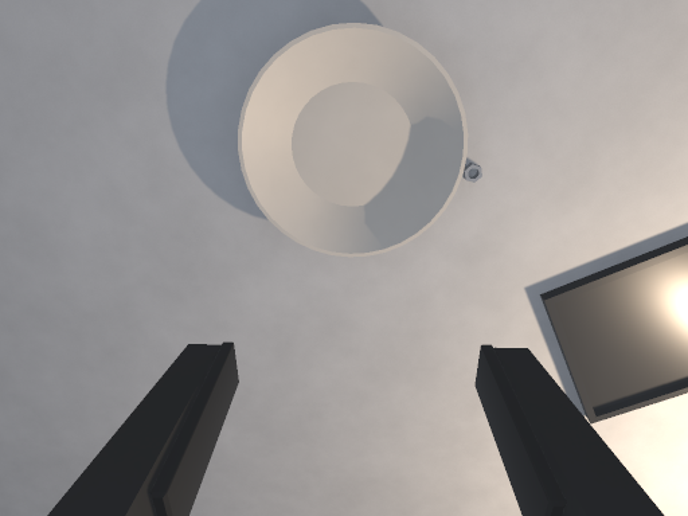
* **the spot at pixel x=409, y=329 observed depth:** 0.4 meters
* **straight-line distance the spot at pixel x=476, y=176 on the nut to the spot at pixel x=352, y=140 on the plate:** 0.1 meters
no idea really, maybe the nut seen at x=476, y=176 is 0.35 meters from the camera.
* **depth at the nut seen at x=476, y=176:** 0.34 meters
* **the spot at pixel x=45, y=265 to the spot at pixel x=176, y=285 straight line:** 0.12 meters
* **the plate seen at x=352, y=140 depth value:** 0.33 meters
